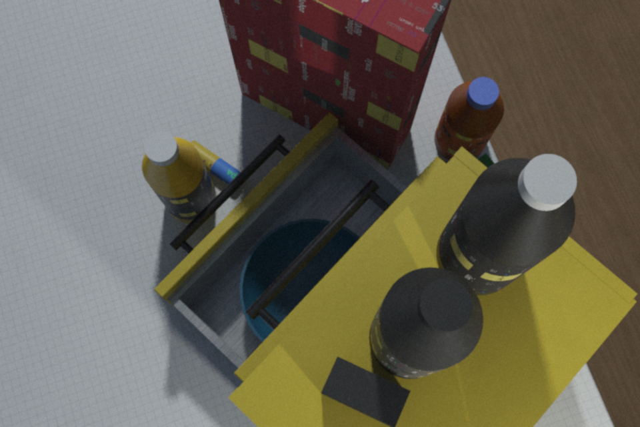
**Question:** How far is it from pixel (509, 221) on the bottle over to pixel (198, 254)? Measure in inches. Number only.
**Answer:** 14.8

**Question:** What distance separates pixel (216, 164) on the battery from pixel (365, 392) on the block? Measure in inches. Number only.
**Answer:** 15.1

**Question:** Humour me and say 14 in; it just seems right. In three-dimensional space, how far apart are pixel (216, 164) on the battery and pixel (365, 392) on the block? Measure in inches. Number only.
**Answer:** 15.1

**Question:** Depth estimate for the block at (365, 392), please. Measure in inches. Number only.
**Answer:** 22.4

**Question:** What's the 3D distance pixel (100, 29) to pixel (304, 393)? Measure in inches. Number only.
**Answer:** 21.8

